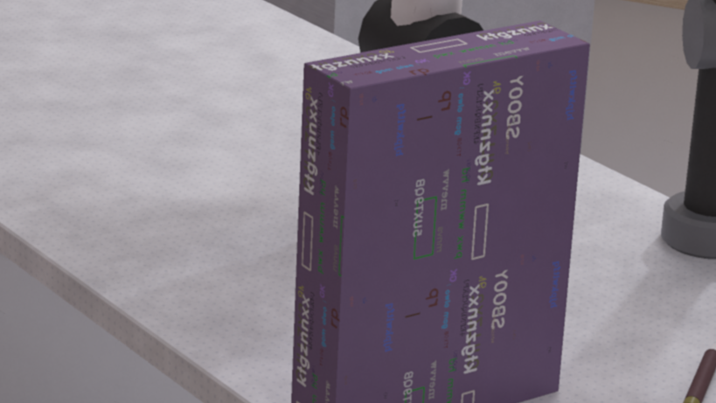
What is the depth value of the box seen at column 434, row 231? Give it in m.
1.6 meters.
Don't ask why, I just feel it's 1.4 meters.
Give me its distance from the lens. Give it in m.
1.6 meters.
